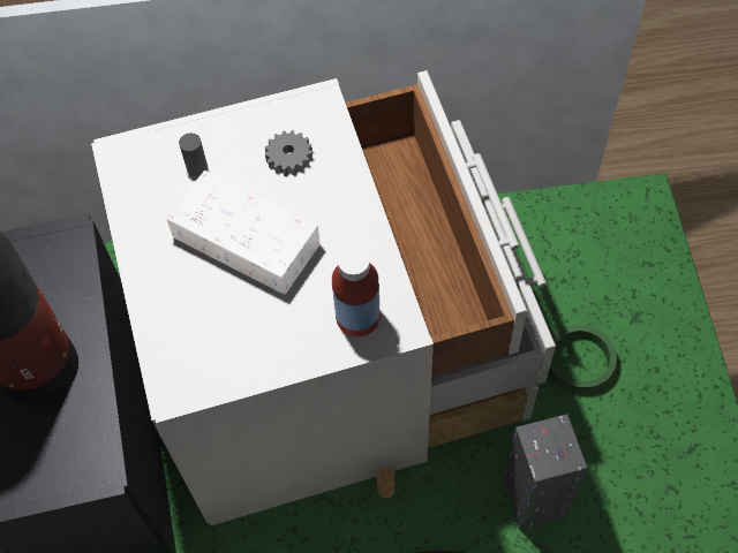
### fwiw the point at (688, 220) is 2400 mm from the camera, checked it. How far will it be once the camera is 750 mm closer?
1650 mm

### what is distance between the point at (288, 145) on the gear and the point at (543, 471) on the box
428 mm

